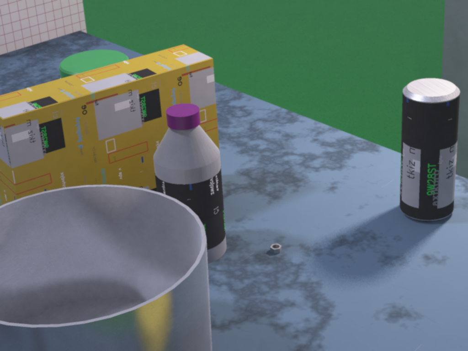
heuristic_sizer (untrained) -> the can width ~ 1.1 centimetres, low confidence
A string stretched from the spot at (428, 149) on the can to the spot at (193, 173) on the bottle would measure 22.7 centimetres.
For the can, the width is 5.2 centimetres.
